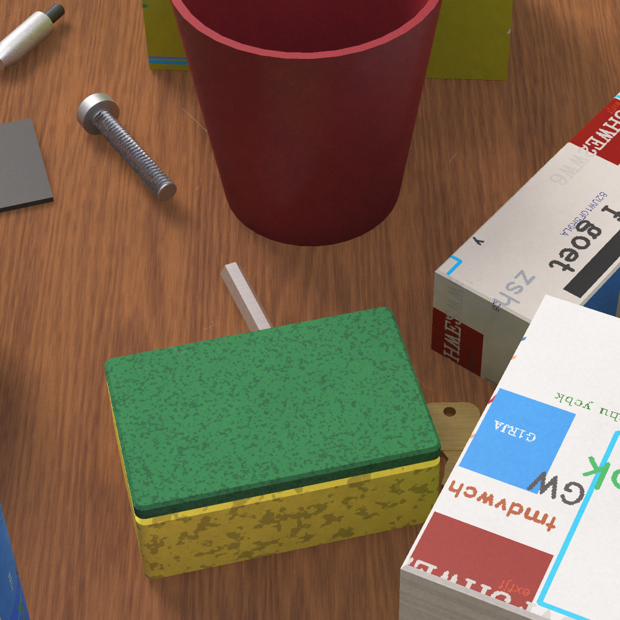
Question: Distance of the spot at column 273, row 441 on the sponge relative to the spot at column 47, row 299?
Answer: 5 inches.

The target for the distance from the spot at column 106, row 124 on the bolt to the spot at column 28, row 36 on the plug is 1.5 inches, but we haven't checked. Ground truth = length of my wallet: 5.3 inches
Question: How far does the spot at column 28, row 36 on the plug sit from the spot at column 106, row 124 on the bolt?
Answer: 2.6 inches.

